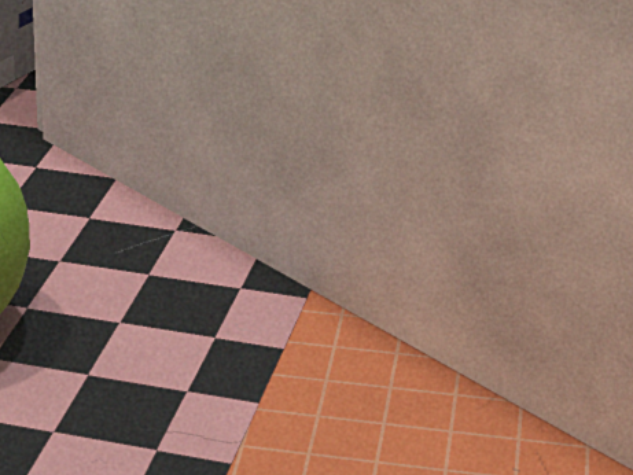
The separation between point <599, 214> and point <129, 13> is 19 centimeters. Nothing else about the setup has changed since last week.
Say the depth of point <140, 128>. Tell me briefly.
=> The camera is separated from point <140, 128> by 65.1 centimeters.
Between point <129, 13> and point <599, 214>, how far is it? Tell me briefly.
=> Measured in 3D, the distance from point <599, 214> to point <129, 13> is 19 centimeters.
